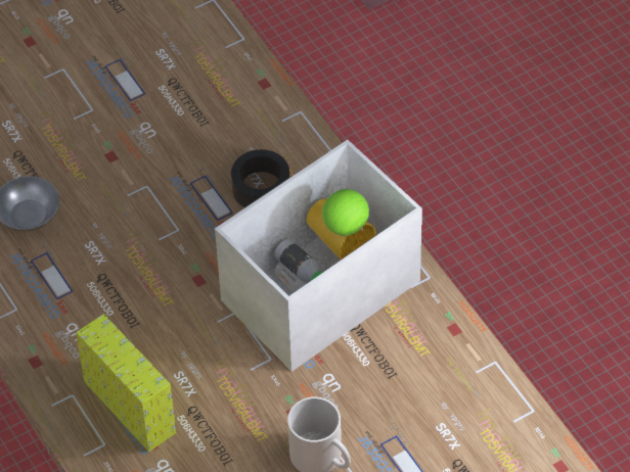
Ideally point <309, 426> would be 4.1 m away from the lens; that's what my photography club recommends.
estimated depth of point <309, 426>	4.3 m
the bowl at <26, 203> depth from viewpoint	4.7 m
